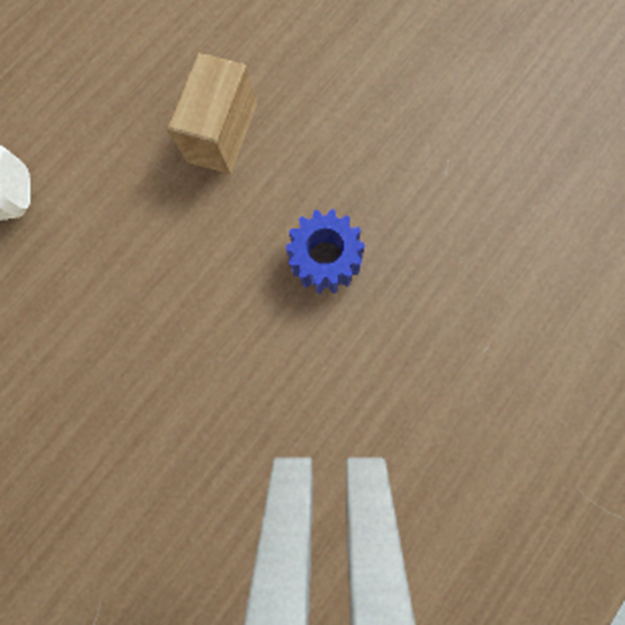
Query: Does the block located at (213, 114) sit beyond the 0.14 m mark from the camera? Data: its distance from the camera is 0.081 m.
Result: No.
